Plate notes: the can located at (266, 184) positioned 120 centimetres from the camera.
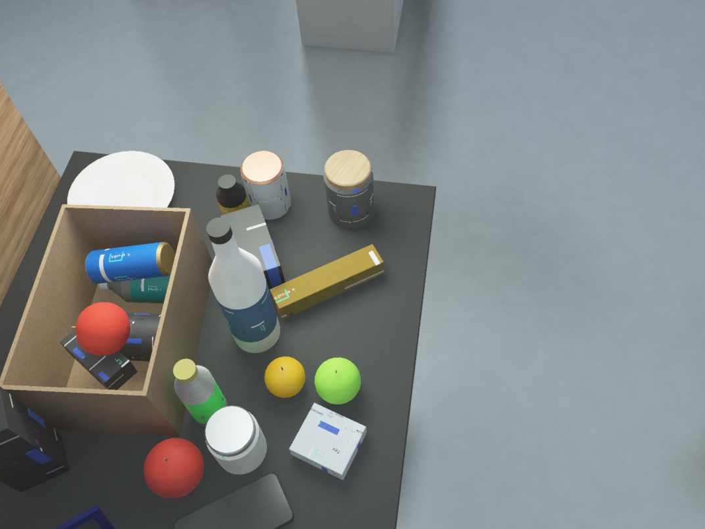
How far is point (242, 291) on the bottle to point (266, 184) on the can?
~28 centimetres
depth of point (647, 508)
~167 centimetres
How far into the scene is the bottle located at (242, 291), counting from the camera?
~99 centimetres
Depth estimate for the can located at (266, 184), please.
120 centimetres
